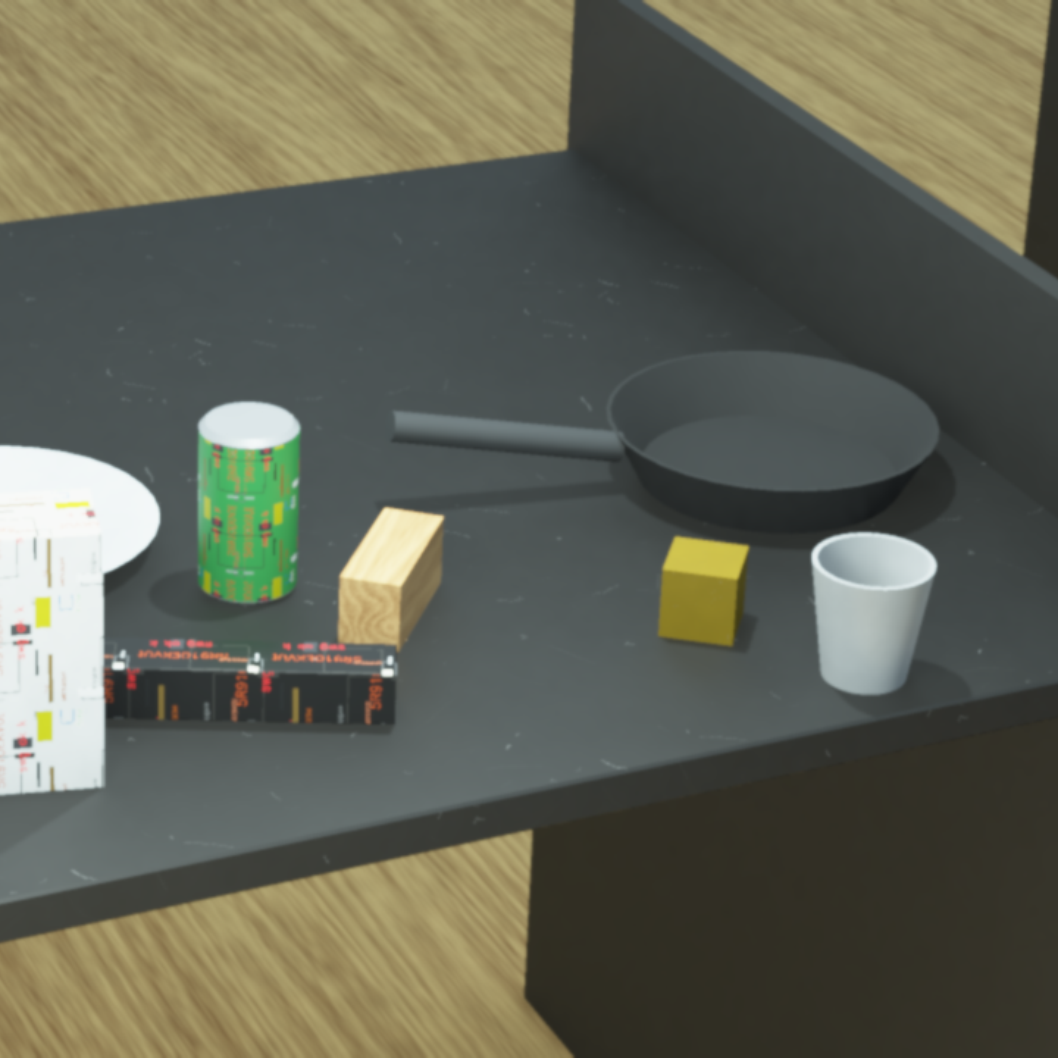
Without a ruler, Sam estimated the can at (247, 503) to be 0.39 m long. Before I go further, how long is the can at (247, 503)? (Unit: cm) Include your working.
Distance from the camera ≈ 251.3 cm
Edge pixels: (249, 403), (249, 604)
Size in pixels = 604 - 403 = 201 px
Focal length ≈ 3800 px
True size = distance from the camera · size in pixels / focal length = 251.3 · 201 / 3800 = 13.3 cm
